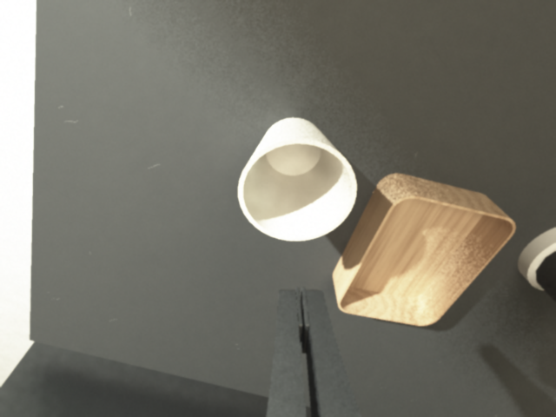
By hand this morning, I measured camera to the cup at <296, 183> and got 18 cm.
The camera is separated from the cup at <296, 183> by 18 cm.
